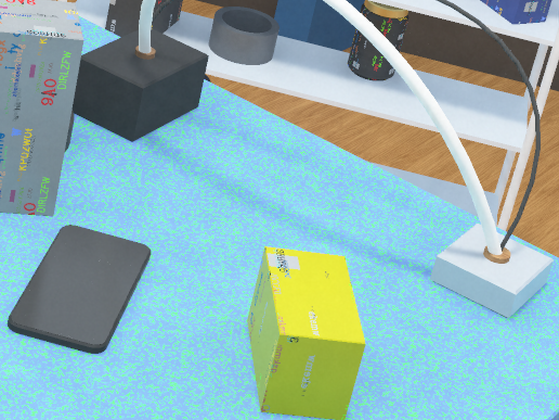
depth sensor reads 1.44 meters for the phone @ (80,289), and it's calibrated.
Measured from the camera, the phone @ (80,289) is 1.44 meters away.
